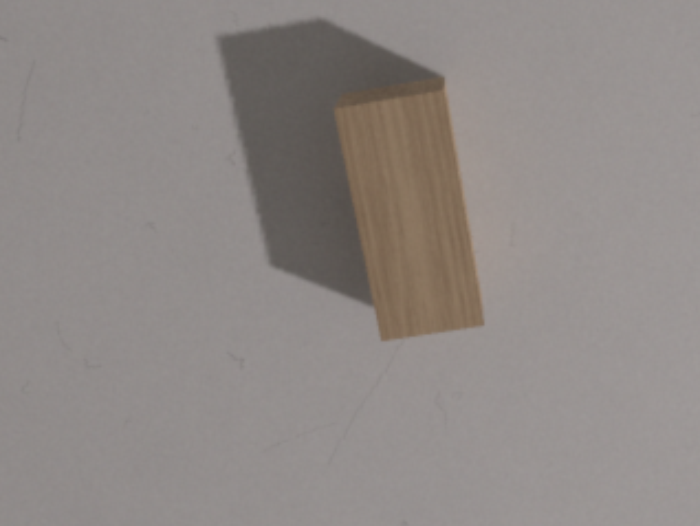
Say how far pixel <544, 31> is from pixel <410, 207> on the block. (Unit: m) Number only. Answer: 0.068
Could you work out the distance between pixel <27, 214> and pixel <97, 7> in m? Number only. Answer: 0.072
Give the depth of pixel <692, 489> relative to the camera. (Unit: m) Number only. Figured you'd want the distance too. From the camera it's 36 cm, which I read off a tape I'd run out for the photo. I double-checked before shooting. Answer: 0.36
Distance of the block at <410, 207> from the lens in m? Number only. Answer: 0.311
